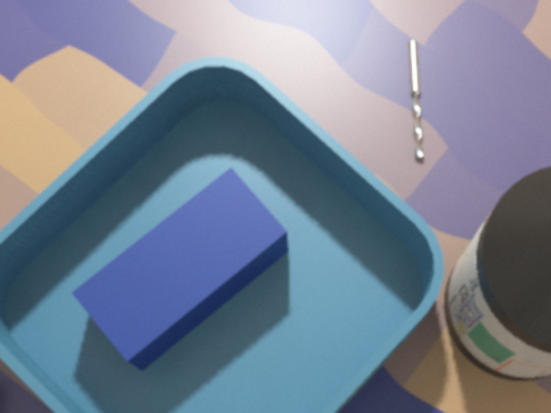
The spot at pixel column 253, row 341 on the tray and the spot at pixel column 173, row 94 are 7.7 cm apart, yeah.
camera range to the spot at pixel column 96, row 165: 28.8 cm
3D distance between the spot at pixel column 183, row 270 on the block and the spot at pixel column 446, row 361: 8.4 cm
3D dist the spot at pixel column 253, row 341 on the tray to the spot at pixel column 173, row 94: 7.7 cm
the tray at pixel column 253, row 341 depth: 29.3 cm
